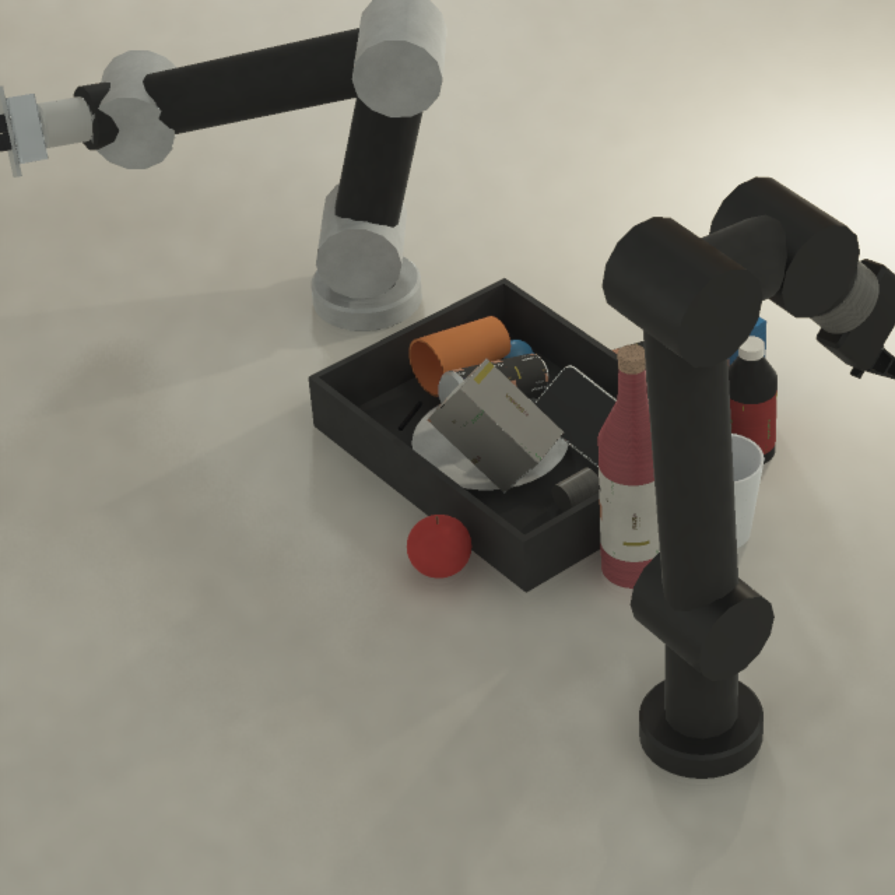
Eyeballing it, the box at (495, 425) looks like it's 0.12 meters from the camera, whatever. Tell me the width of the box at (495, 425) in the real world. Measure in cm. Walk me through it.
Distance ≈ 290.5 cm
Edge pixels: (456, 389), (536, 465)
Apparent size = √((536 - 456)² + (465 - 389)²) = 110 px
Focal length ≈ 2570 px
True size = distance × apparent size / focal length = 290.5 × 110 / 2570 = 12.4 cm
